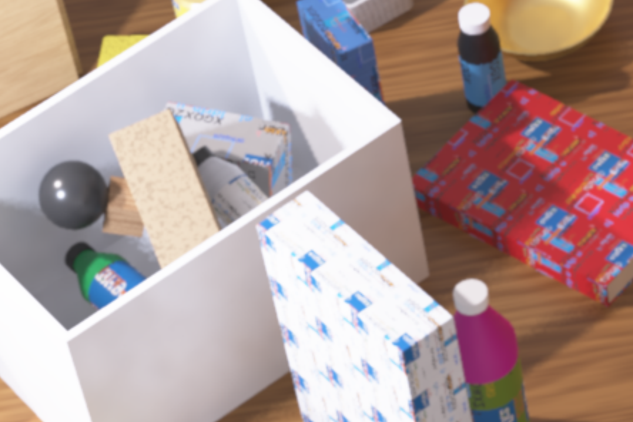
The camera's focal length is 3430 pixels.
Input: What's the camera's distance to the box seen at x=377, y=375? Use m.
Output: 2.96 m.
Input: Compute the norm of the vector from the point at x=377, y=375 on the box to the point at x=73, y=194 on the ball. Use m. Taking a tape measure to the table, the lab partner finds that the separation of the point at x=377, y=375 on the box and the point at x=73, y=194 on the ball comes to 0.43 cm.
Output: That 0.43 cm doesn't fit this picture. I'd estimate 0.43 m.
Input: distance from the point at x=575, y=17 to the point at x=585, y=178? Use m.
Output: 0.25 m.
